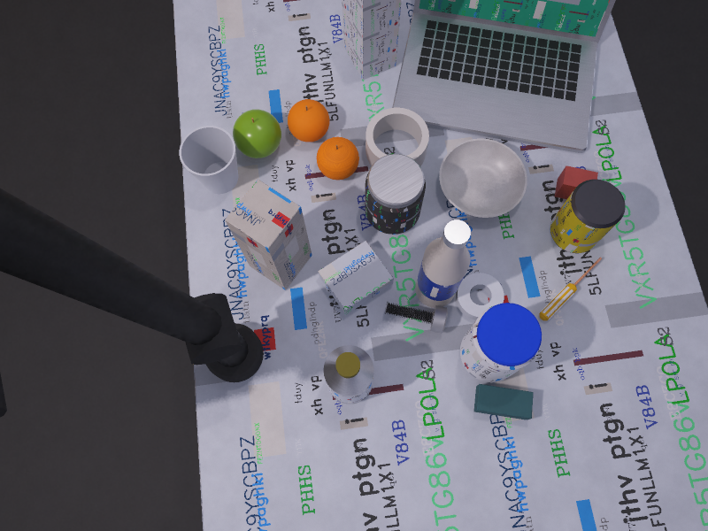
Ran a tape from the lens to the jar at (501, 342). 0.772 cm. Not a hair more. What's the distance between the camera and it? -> It looks closer to 0.772 metres, so I'd double-check that 0.772 cm.
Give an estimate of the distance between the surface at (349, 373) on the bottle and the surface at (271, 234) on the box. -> 0.196 metres
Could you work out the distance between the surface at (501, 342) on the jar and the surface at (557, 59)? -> 0.545 metres
